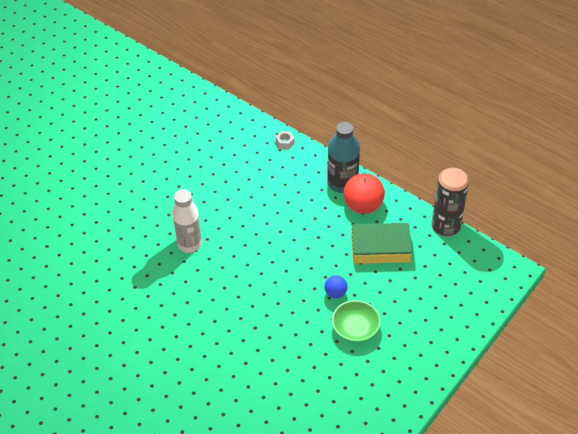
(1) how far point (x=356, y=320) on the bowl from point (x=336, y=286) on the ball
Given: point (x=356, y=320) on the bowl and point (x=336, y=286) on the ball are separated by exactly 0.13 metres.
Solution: 0.13 metres.
